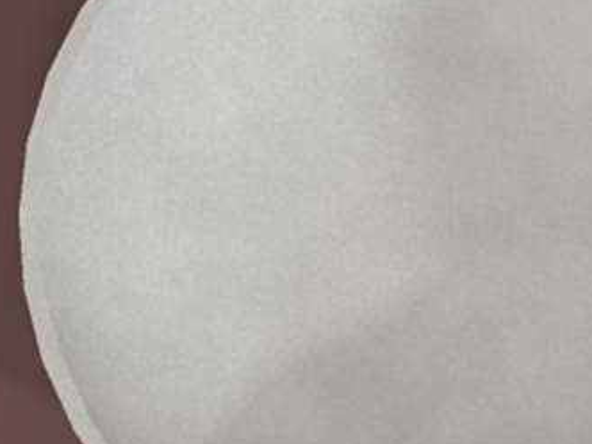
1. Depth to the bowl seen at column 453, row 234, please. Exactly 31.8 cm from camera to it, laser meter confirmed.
31.8 cm.
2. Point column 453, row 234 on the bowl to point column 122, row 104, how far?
6.3 cm.
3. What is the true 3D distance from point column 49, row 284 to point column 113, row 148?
3.1 cm.
